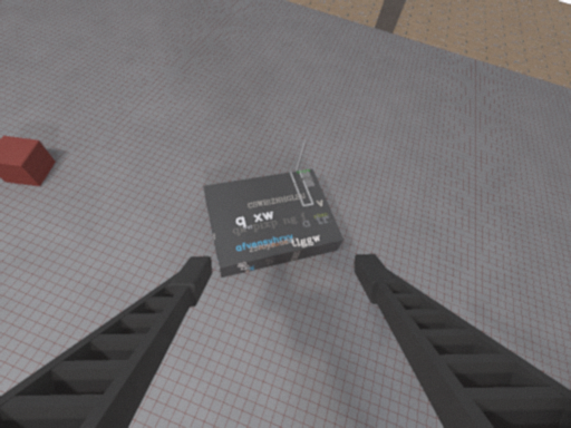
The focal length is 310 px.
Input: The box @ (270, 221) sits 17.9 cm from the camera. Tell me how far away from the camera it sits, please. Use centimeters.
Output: 17.9 centimetres
